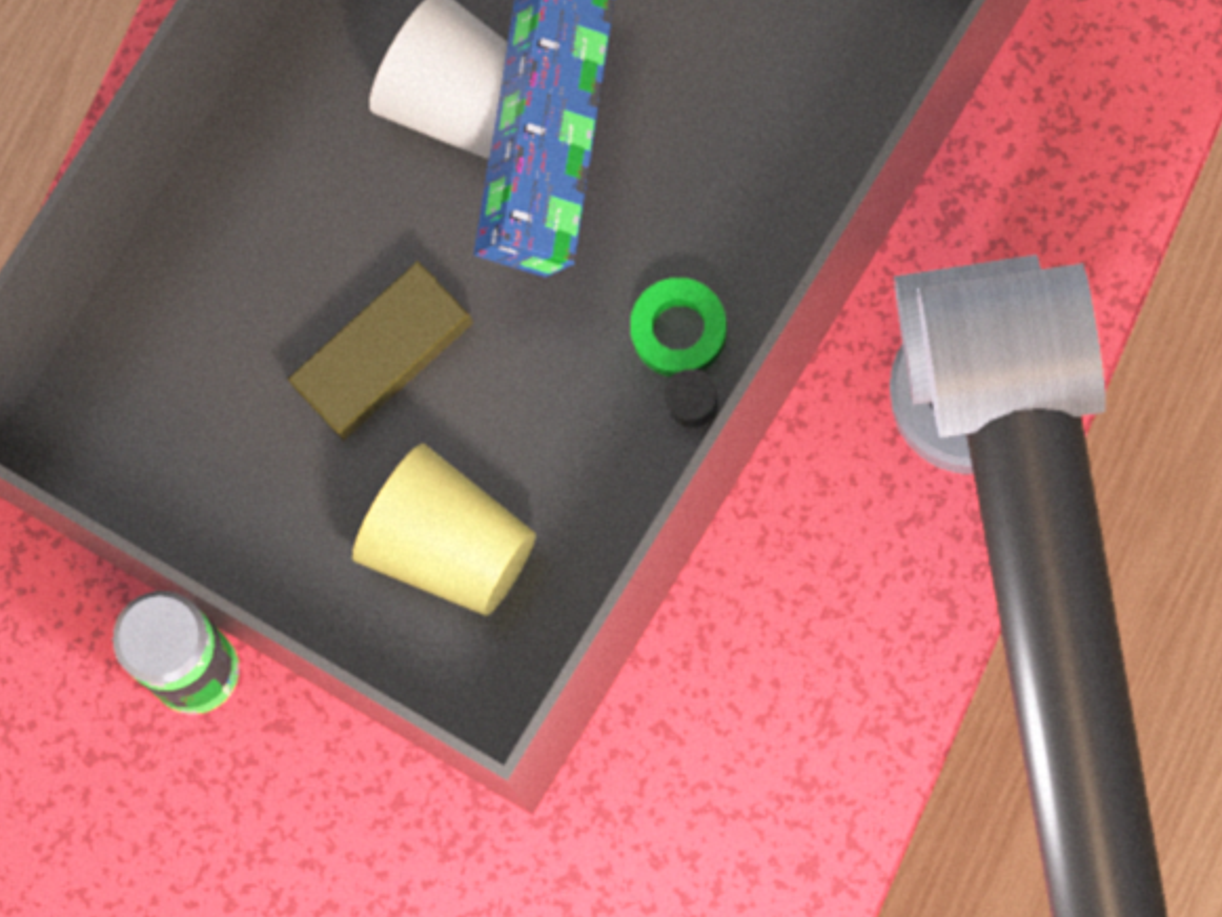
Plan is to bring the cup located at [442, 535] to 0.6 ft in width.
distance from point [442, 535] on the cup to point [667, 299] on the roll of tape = 0.7 ft
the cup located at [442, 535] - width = 0.3 ft
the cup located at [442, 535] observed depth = 8.7 ft
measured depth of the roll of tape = 8.9 ft
